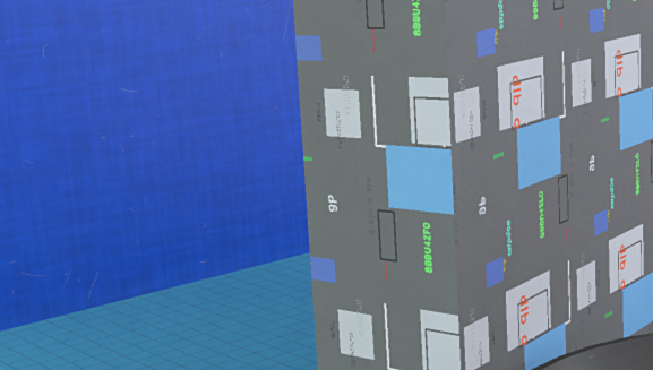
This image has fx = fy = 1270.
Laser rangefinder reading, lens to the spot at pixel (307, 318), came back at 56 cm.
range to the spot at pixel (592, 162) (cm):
39.6
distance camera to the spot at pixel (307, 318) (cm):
56
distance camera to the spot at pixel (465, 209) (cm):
34.1
